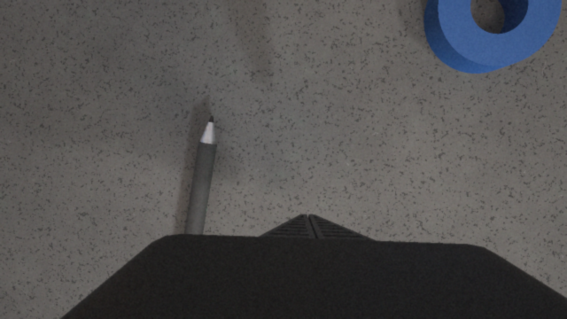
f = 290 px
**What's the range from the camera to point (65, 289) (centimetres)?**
21cm

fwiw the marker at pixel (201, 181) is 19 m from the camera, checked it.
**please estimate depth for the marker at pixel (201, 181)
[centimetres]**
19 m can't be right. It looks like about 19cm.

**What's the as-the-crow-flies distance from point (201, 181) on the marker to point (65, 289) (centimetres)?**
13cm

